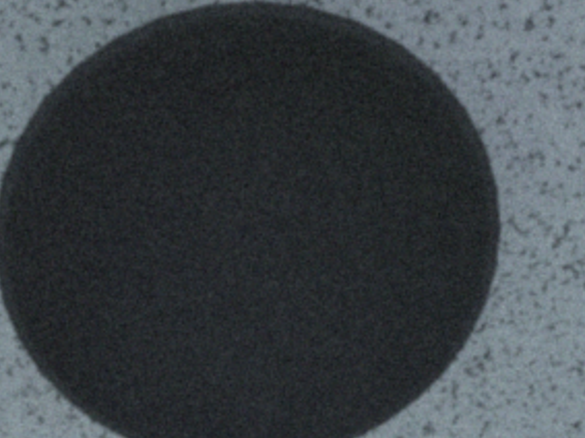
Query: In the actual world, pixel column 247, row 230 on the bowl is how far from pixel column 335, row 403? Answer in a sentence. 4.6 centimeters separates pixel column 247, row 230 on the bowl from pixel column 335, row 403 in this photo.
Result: A straight line from pixel column 247, row 230 on the bowl to pixel column 335, row 403 would be 4.6 centimeters long.
